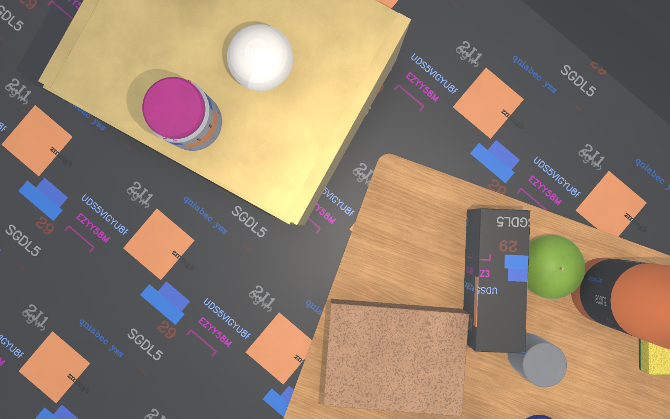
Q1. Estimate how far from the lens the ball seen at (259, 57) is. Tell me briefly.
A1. The ball seen at (259, 57) has a depth from the camera of 793 millimeters.

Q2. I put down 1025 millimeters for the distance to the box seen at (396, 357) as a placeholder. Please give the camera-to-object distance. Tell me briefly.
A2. In camera coordinates, the box seen at (396, 357) has a depth of 1005 millimeters.

